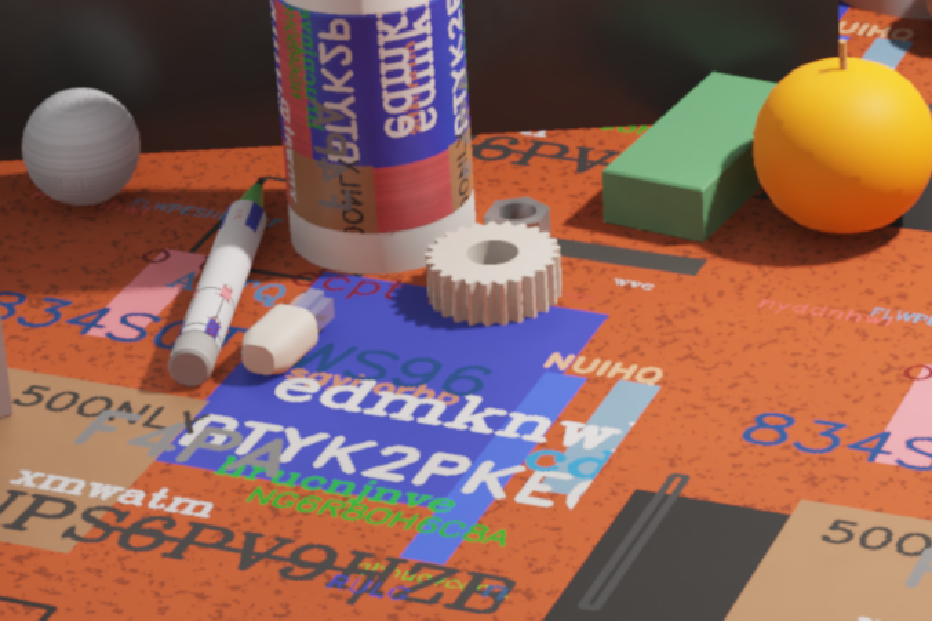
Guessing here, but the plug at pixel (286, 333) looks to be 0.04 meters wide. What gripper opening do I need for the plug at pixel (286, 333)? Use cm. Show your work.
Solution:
Depth ≈ 121.1 cm
Edges: (270, 312), (306, 352)
Size in the image = √((306 − 270)² + (352 − 312)²) = 54 px
Focal length ≈ 3860 px
True size = depth × size in the image ÷ focal length = 121.1 × 54 ÷ 3860 = 1.7 cm
